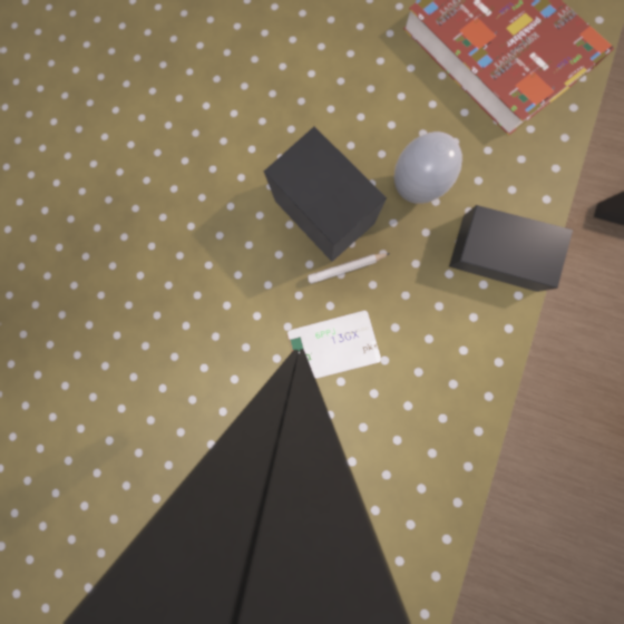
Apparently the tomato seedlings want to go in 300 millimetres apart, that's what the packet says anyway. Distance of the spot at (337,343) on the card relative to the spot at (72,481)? 317 millimetres
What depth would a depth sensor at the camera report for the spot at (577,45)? 225 millimetres
